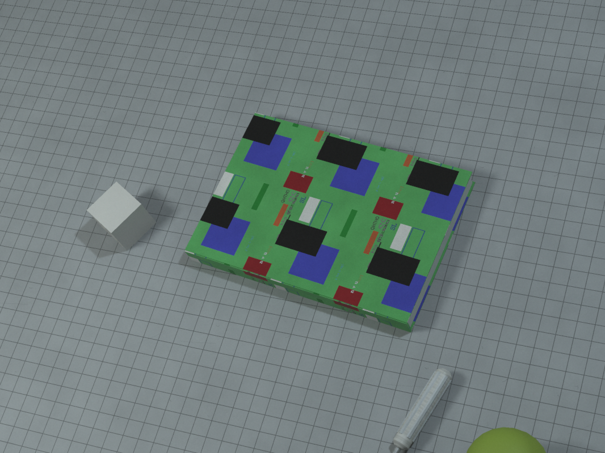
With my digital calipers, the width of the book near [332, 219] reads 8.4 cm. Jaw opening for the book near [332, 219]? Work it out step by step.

Real size = 8.4 cm (from the question)
So the width is 8.4 cm.
